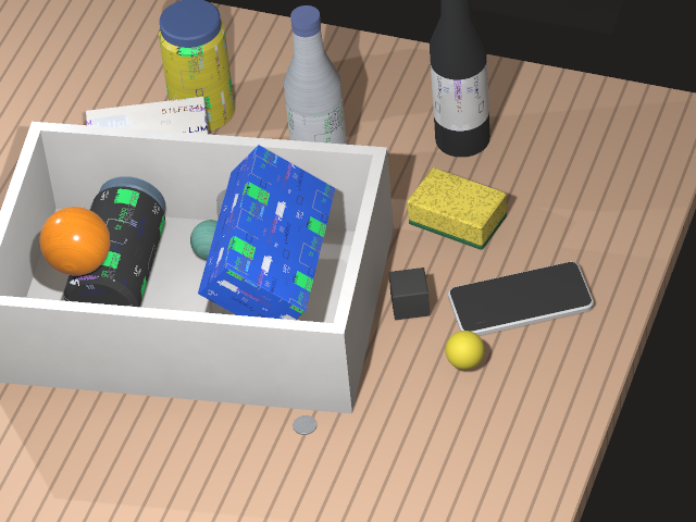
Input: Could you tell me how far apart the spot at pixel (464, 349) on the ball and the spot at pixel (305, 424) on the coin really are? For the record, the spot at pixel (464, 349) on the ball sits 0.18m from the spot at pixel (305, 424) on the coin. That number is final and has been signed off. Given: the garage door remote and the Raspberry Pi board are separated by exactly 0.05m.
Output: Straight line: 0.18m.
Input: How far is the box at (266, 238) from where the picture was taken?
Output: It's 2.96m away.
